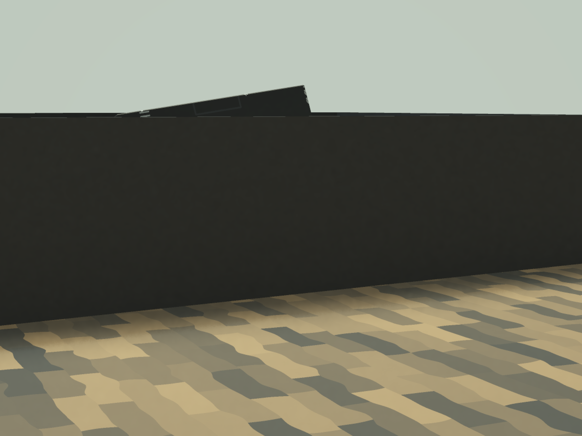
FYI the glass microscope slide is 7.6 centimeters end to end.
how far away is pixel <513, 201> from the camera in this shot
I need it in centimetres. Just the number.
82.8
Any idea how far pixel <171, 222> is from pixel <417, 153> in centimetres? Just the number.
19.8
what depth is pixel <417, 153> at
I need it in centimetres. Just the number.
77.4
